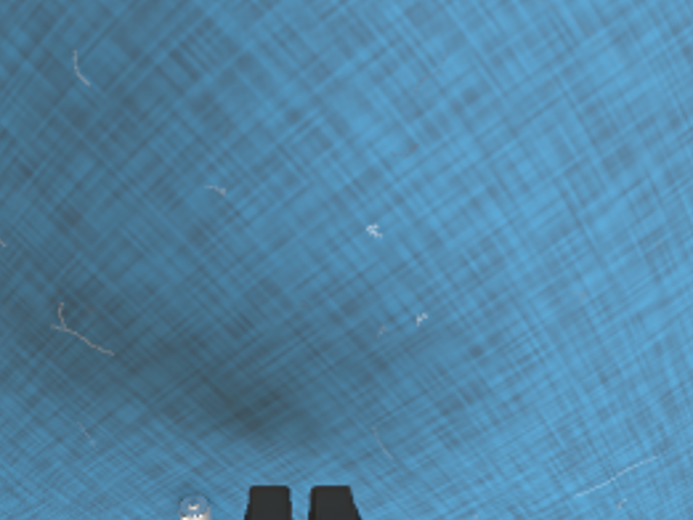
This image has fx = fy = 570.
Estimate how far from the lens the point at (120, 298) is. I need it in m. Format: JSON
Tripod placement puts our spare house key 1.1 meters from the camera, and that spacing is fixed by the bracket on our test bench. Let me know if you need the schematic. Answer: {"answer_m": 0.14}
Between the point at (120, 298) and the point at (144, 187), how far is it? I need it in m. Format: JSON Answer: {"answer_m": 0.03}
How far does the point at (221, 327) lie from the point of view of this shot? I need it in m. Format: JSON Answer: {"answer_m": 0.14}
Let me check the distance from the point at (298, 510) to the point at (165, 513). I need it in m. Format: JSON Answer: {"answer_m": 0.05}
